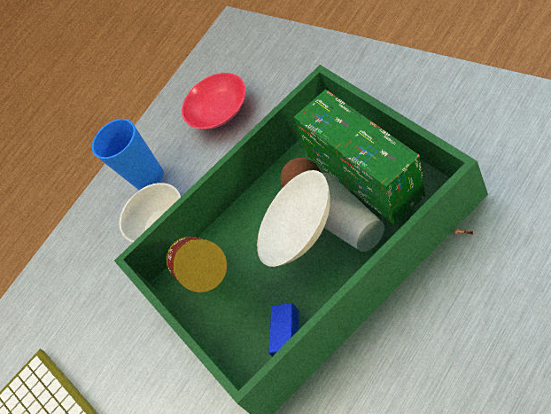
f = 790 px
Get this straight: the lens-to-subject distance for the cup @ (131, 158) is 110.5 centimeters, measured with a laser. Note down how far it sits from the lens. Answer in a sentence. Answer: Along the camera's viewing axis, the cup @ (131, 158) is 110.5 centimeters out.
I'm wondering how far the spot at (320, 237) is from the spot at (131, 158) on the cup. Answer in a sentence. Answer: The 3D distance between the spot at (131, 158) on the cup and the spot at (320, 237) comes to 29.5 centimeters.
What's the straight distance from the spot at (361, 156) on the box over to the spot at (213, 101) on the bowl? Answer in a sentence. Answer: As the crow flies, the spot at (361, 156) on the box to the spot at (213, 101) on the bowl is 38.3 centimeters.
